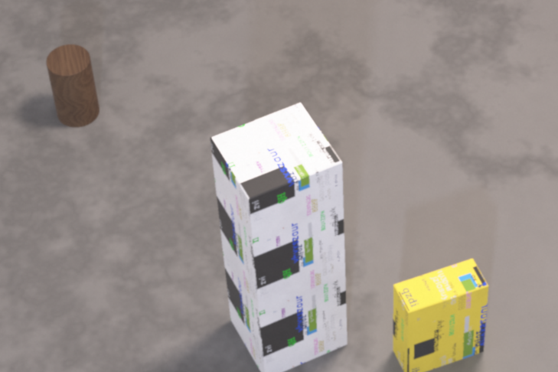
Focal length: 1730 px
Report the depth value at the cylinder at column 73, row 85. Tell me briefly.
Approximately 152 cm.
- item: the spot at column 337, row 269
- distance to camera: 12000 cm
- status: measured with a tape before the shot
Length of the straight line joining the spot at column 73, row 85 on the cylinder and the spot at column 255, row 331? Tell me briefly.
31 cm
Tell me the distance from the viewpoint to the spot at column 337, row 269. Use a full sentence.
It looks closer to 131 cm, so I'd double-check that 12000 cm.
